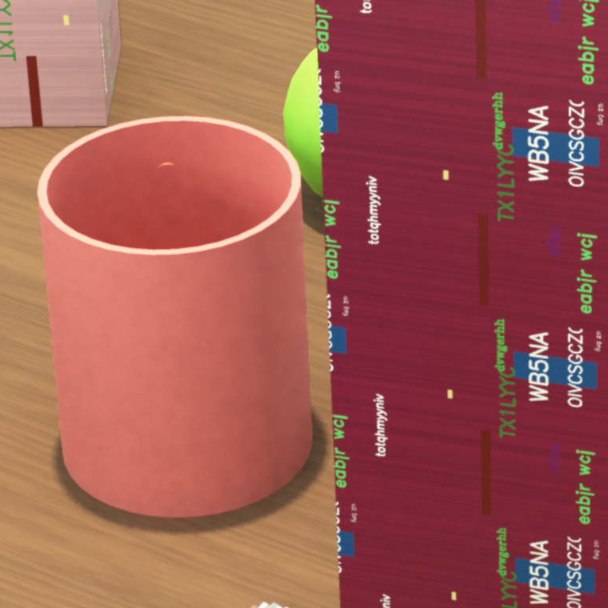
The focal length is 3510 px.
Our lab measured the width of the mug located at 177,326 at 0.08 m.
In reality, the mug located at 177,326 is 0.08 m wide.
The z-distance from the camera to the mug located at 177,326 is 1.07 m.
